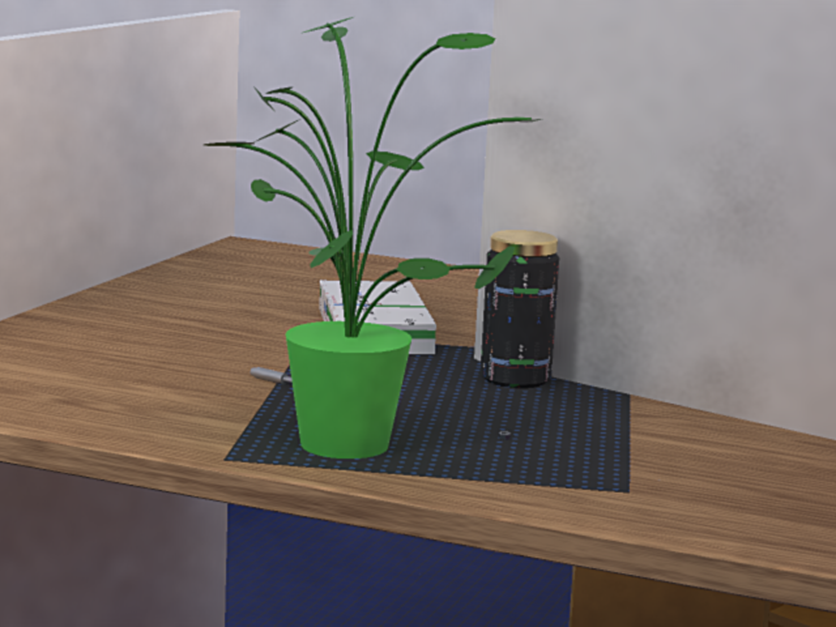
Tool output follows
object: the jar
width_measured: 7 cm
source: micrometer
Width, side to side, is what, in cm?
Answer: 7 cm
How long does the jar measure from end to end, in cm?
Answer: 15 cm
